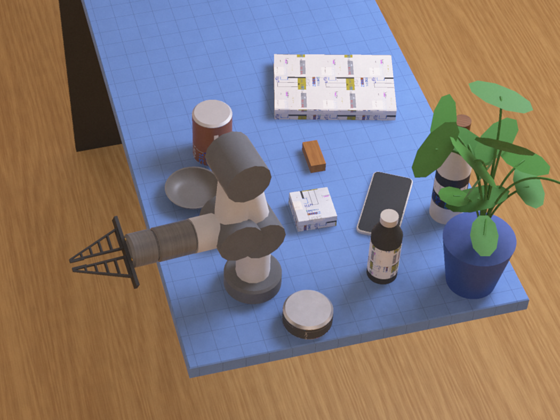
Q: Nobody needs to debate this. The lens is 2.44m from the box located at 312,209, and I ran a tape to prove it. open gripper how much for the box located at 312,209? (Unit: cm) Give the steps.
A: Depth = 244.0 cm (your figure)
Opposite edges: (291, 212), (333, 206)
Size in the image = sqrt((333 - 291)^2 + (212 - 206)^2) = 42 px
Focal length ≈ 1360 px
Physical size = depth * size in the image / focal length = 244.0 * 42 / 1360 = 7.5 cm
